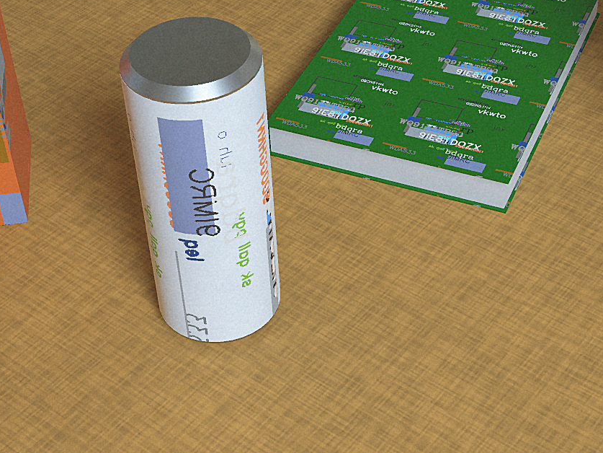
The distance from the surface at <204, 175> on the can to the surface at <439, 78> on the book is 21 centimeters.
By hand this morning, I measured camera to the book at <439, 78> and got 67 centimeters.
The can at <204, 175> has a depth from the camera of 49 centimeters.
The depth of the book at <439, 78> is 67 centimeters.
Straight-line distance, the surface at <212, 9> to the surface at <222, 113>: 31 centimeters.
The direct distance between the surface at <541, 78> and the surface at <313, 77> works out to 12 centimeters.
